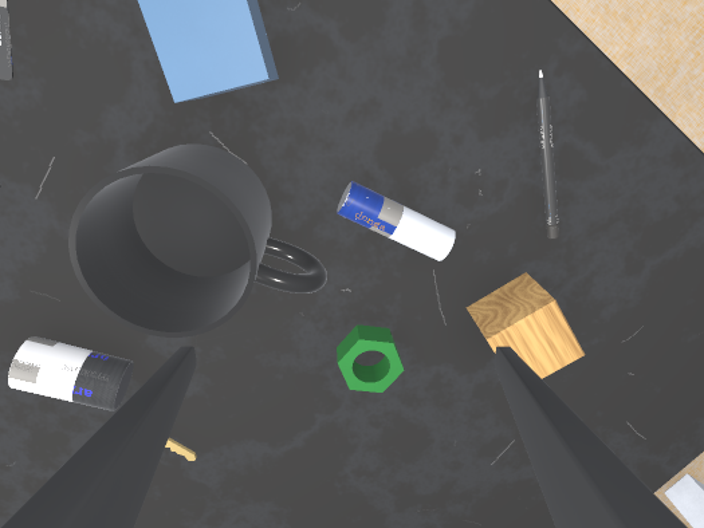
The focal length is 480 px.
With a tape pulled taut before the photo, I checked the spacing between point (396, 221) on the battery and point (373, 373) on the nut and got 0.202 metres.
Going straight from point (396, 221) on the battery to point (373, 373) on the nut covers 0.202 metres.
